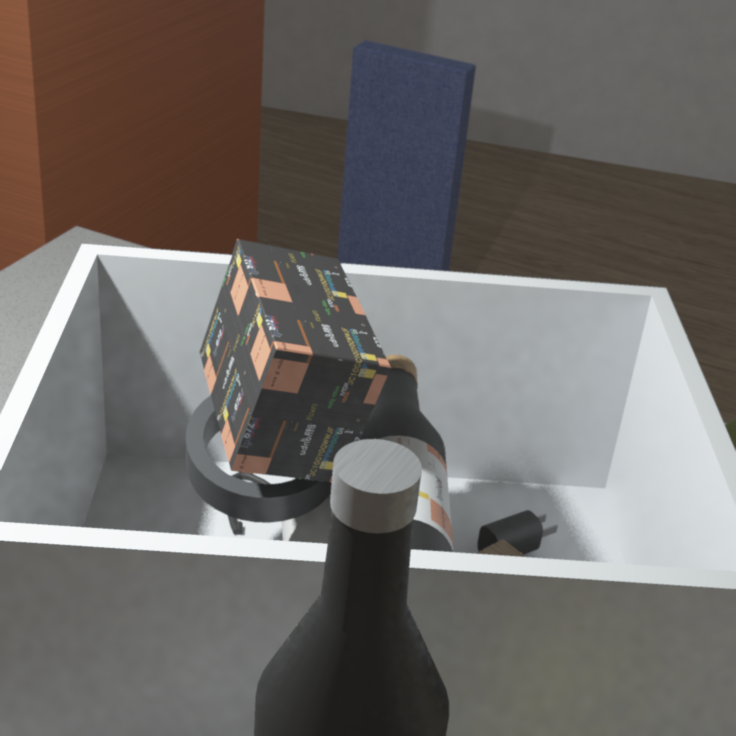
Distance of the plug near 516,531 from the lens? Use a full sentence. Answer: The distance from the camera to the plug near 516,531 is 79.5 centimetres.
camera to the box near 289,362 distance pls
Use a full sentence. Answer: In camera coordinates, the box near 289,362 has a depth of 62.3 centimetres.
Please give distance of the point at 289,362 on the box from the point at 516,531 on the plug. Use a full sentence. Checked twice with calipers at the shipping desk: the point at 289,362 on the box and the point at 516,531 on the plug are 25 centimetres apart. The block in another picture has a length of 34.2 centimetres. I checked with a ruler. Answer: A straight line from the point at 289,362 on the box to the point at 516,531 on the plug would be 25 centimetres long.
